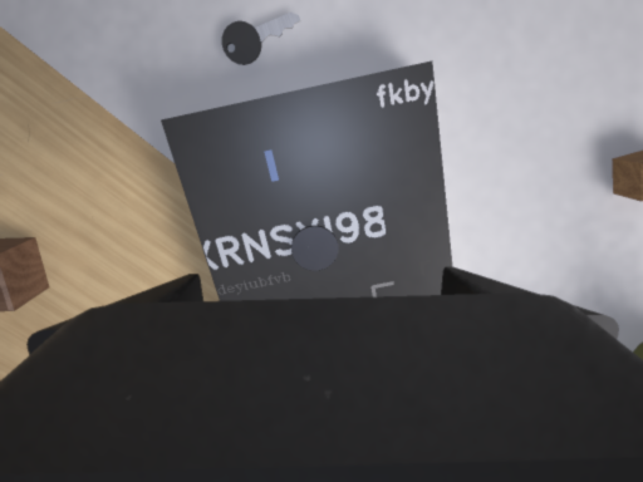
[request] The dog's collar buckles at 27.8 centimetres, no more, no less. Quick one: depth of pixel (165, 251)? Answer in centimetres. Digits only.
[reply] 21.4
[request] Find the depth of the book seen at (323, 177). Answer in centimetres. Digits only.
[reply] 18.1
